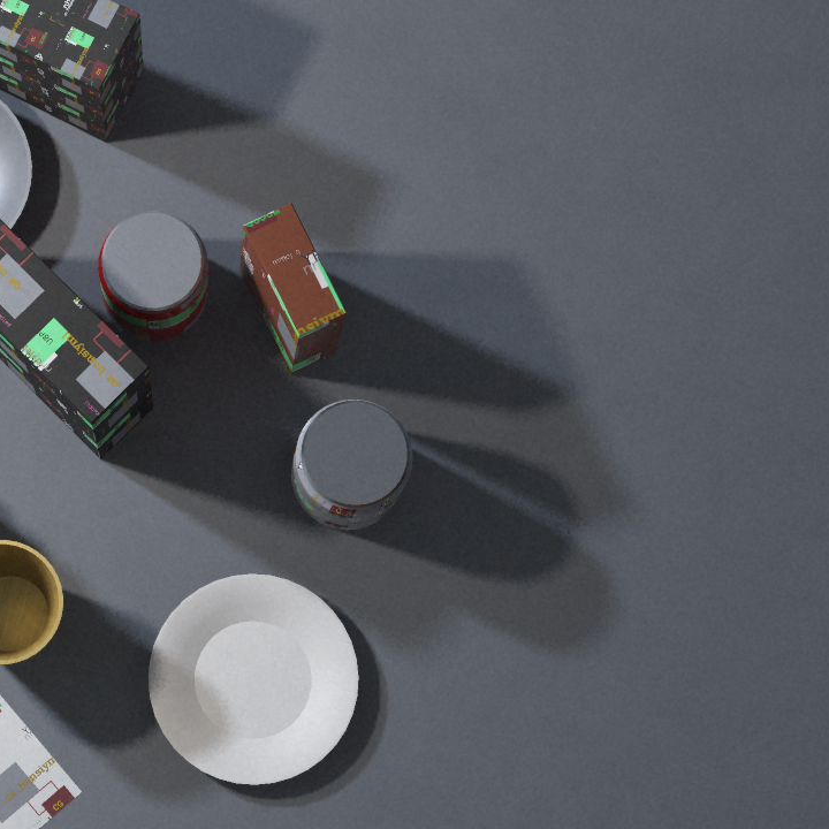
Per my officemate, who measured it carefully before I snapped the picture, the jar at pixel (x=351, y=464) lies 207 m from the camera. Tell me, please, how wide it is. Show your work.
207 m can't be right, so I'll go by the picture.
Distance from the camera ≈ 207.3 cm
Endpoints: (298, 438), (401, 490)
Size in pixels = √((401 - 298)² + (490 - 438)²) = 115 px
Focal length ≈ 2840 px
Actual size = distance from the camera · size in pixels / focal length = 207.3 · 115 / 2840 = 8.4 cm
